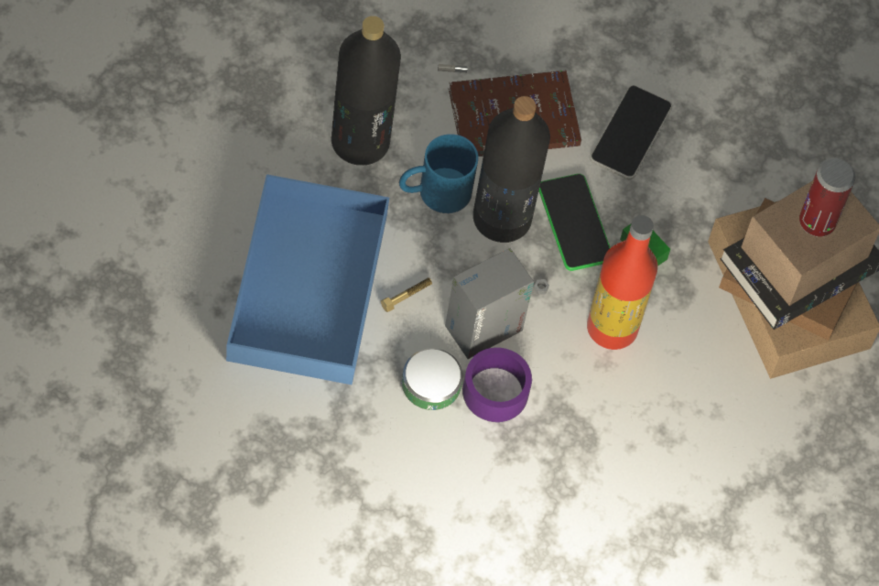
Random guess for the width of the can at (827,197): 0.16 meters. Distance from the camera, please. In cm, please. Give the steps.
Actual size ≈ 5.1 cm
Endpoints: (809, 190), (844, 204)
Size in pixels = √((844 − 809)² + (204 − 190)²) = 38 px
Focal length ≈ 2860 px
Distance = focal length × actual size / size in pixels = 2860 × 5.1 / 38 = 383.8 cm
